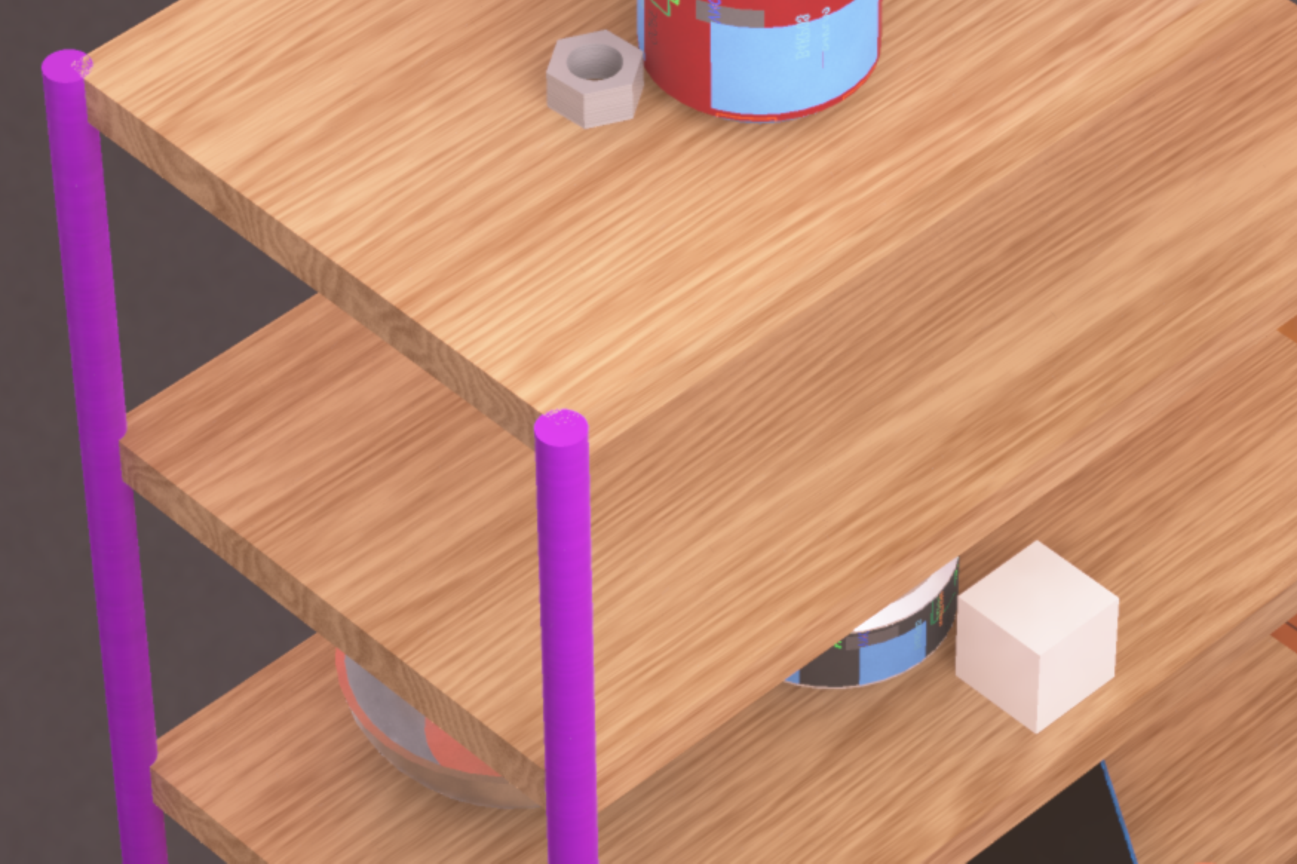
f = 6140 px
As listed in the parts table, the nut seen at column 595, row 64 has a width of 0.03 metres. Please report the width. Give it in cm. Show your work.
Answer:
True size = 3.0 cm (as stated)
So the width is 3.0 cm.
